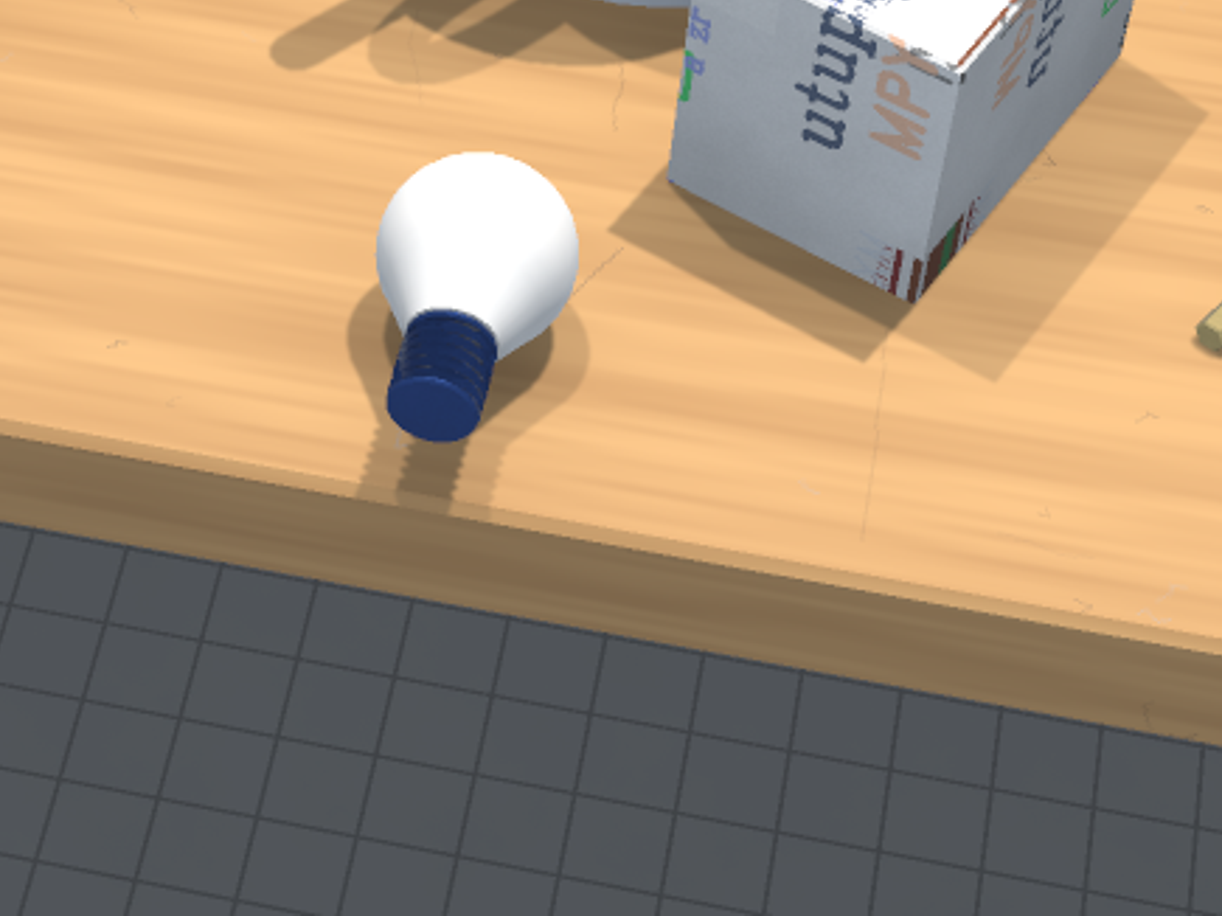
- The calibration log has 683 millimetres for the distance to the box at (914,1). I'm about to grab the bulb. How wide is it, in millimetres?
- 28 millimetres wide.
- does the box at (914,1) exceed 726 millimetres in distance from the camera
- nope
